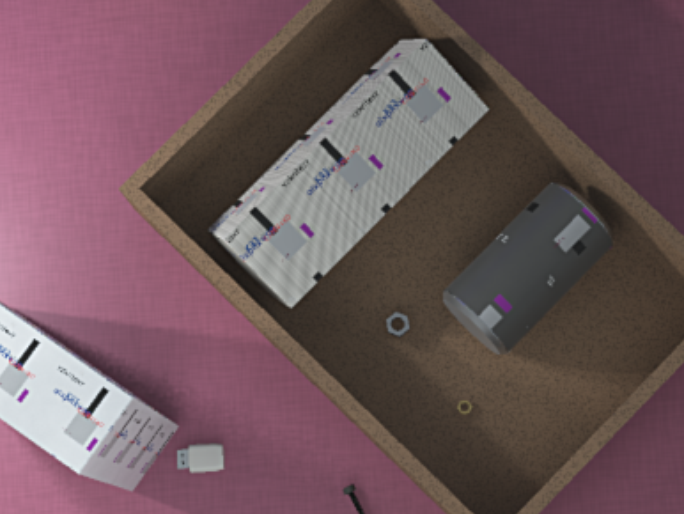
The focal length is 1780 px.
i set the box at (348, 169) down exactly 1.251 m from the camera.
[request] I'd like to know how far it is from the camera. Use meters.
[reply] 1.251 m.
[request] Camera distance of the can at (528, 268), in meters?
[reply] ~1.247 m.
